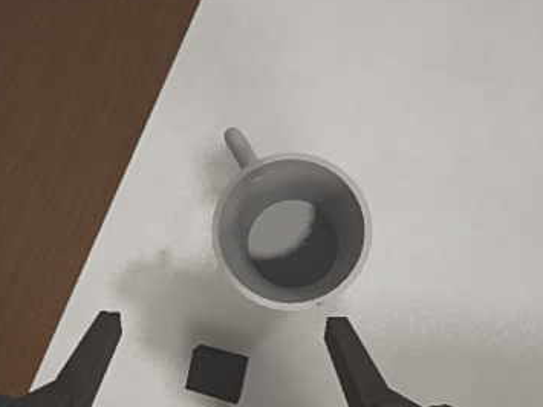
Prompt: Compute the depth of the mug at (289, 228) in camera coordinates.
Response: About 26.1 cm.

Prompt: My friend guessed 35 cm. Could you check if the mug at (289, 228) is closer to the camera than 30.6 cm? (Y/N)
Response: Y

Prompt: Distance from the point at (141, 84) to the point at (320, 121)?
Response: approx 121.5 cm

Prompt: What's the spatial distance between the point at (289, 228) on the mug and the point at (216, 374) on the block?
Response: I get 11.2 cm.

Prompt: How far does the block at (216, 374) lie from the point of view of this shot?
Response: About 23.2 cm from the camera.

